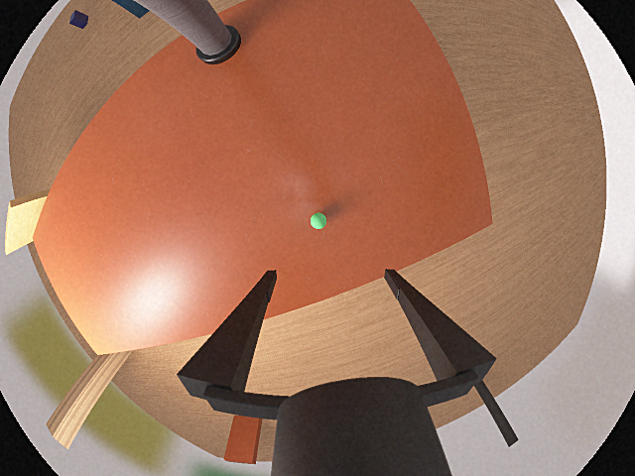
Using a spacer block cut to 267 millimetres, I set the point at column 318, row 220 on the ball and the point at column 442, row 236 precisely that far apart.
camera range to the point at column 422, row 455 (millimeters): 30
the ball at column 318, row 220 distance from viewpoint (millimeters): 369
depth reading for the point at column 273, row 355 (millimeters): 1569
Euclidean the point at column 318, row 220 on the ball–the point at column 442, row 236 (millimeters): 267
